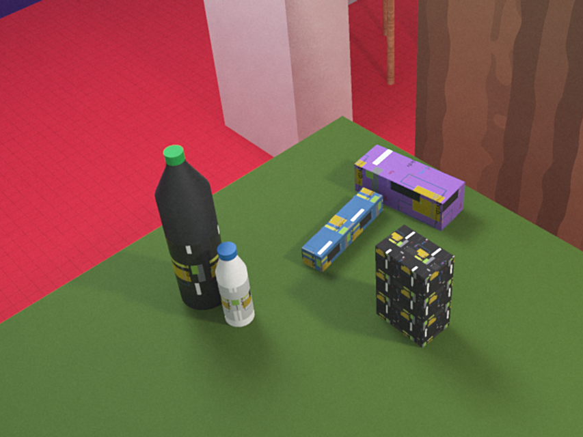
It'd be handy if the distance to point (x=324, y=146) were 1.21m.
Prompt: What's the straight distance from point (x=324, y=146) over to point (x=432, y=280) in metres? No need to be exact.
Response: 0.57m

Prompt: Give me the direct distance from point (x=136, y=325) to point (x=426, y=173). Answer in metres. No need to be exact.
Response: 0.59m

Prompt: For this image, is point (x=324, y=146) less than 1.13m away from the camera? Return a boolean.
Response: False

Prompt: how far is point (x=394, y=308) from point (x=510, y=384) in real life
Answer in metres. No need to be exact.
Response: 0.21m

